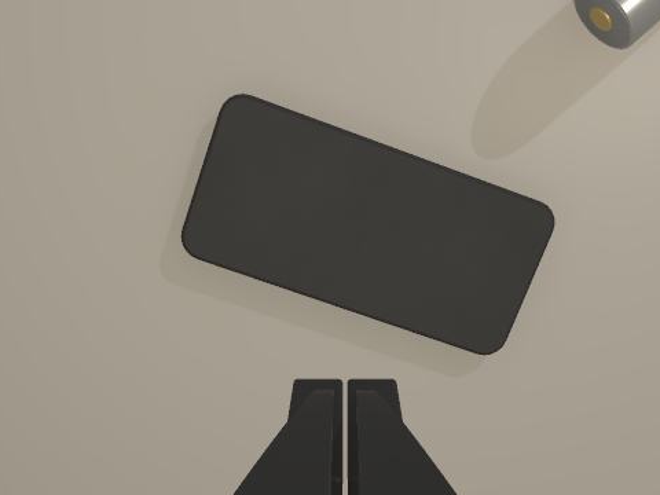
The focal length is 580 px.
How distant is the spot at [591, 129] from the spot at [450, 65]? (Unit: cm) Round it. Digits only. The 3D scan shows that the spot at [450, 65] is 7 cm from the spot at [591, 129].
7
